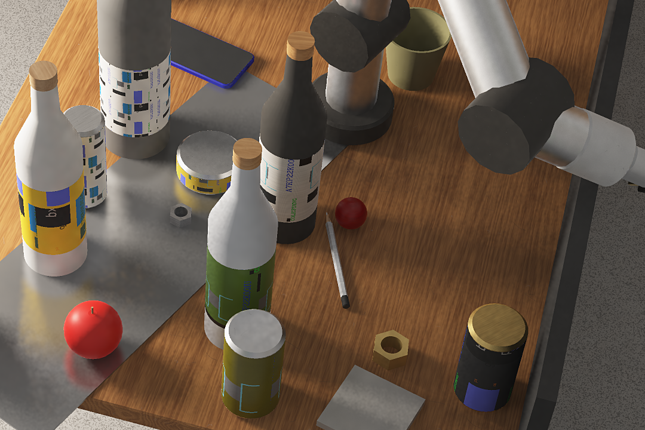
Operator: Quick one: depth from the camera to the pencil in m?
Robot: 1.97m
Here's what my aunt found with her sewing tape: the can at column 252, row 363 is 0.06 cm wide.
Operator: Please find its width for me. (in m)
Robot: About 0.06m, going by the photo. Is 0.06 cm a typo?
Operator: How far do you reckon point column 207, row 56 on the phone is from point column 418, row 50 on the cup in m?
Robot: 0.29m
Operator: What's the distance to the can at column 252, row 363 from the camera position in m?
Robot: 1.74m
